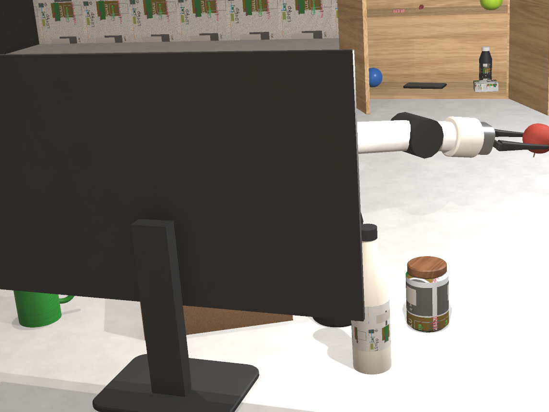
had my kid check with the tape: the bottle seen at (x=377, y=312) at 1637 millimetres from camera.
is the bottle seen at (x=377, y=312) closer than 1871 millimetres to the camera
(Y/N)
Y
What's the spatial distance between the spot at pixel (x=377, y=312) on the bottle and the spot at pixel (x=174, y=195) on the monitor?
It comes to 432 millimetres.
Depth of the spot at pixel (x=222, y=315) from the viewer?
The camera is 1888 millimetres from the spot at pixel (x=222, y=315).
